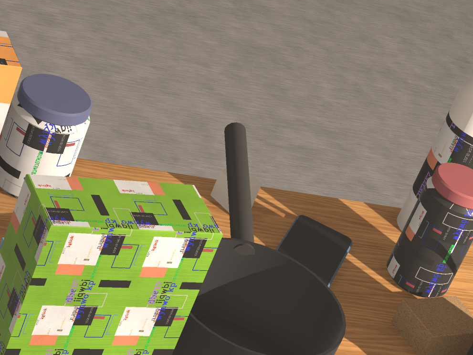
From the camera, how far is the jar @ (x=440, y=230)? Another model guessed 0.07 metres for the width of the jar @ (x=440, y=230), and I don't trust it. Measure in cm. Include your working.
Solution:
Real span ≈ 7.1 cm
Opposite edges: (410, 215), (470, 245)
Span in pixels = sqrt((470 - 410)^2 + (245 - 215)^2) = 67 px
Focal length ≈ 1600 px
Depth = focal length * real span / span in pixels = 1600 * 7.1 / 67 = 169.6 cm
